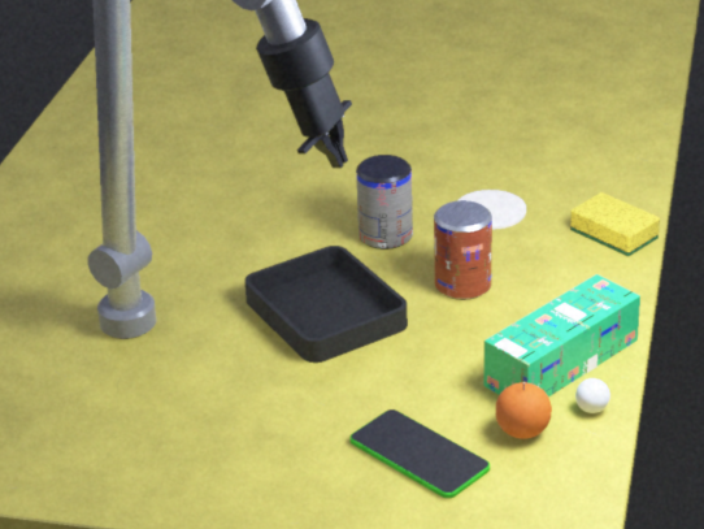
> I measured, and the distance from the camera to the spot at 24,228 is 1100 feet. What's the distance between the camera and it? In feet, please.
It looks closer to 8 feet, so I'd double-check that 1100 feet.
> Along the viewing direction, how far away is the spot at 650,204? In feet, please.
8 feet
